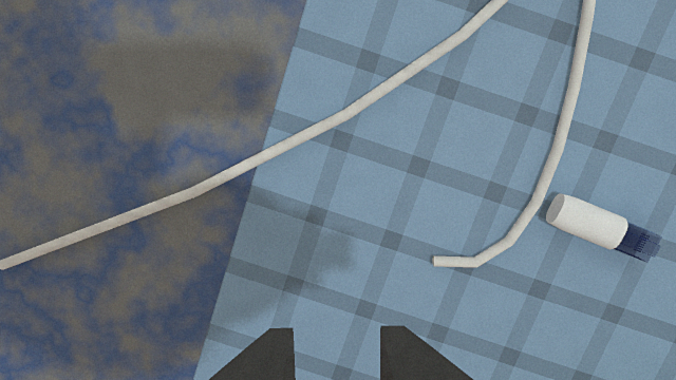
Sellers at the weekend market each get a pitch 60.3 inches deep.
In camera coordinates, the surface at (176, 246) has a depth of 8.7 inches.
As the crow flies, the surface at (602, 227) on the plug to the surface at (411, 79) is 3.7 inches.
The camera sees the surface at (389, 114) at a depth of 8.1 inches.
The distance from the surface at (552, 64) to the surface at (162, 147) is 6.3 inches.
